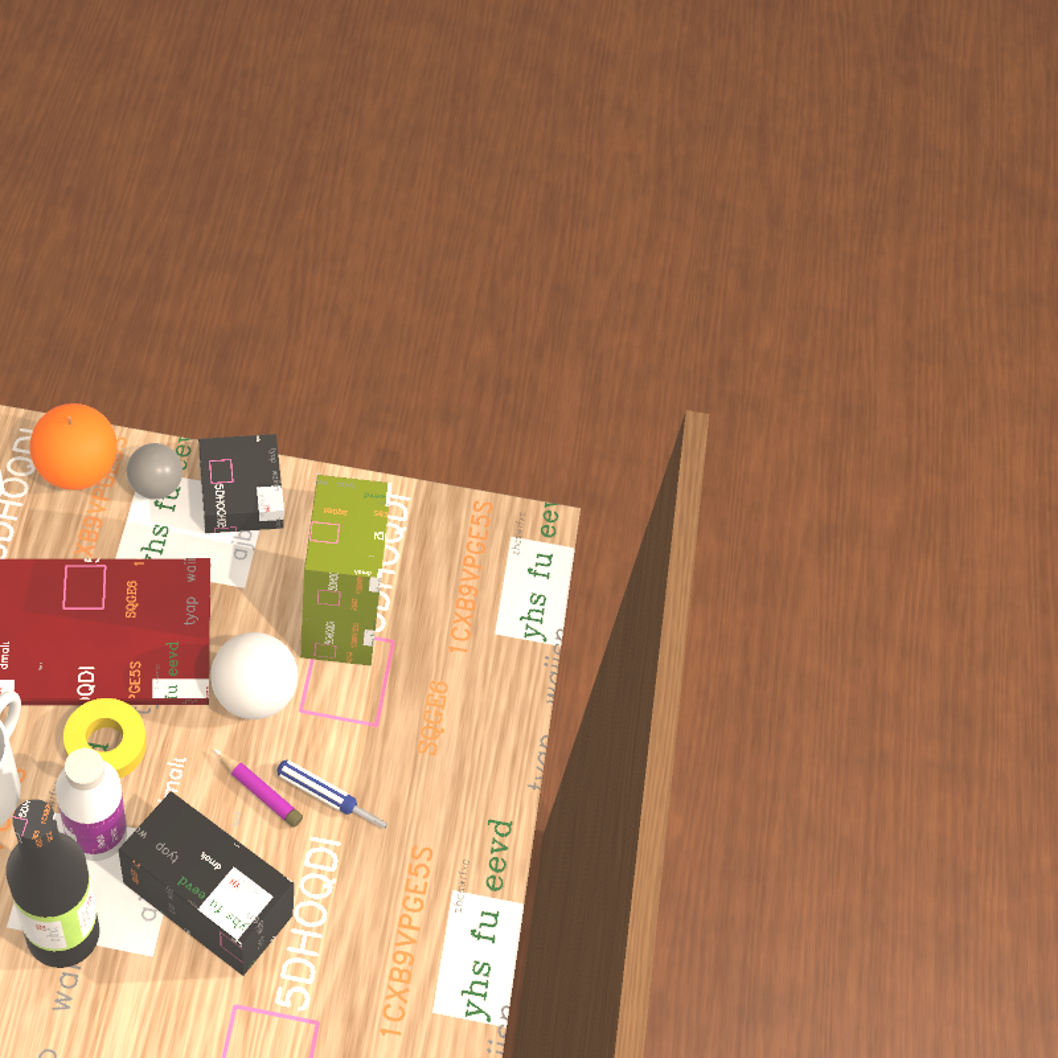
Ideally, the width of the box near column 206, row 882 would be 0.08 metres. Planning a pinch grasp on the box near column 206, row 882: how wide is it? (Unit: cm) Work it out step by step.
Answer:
Distance from the camera: about 148.2 cm
Edges: (174, 922), (237, 841)
Size in pixels = sqrt((237 - 174)^2 + (922 - 841)^2) = 103 px
Focal length: about 1870 px
Real size = distance from the camera * size in pixels / focal length = 148.2 * 103 / 1870 = 8.2 cm
